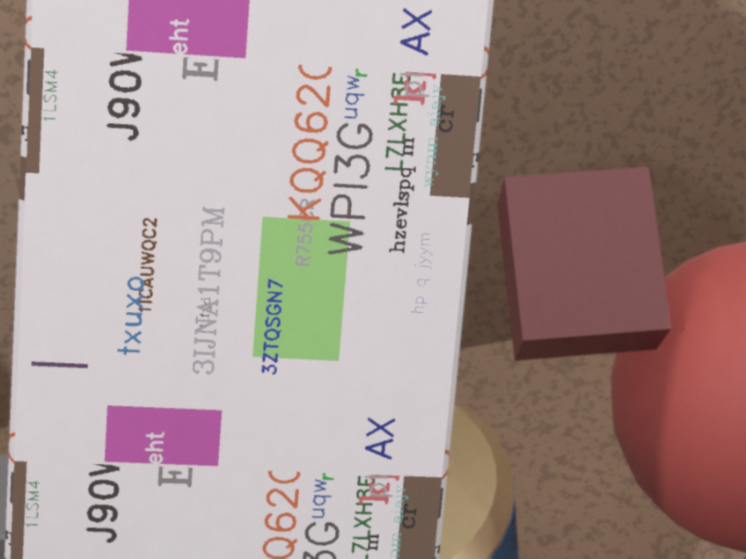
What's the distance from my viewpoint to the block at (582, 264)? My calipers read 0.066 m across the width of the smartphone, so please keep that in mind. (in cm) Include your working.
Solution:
Actual size ~ 3.3 cm
Opposite edges: (505, 271), (661, 254)
Size in pixels = sqrt((661 - 505)**2 + (271 - 254)**2) = 157 px
Focal length ~ 1910 px
Distance from the camera = focal length * actual size / size in pixels = 1910 * 3.3 / 157 = 40.1 cm
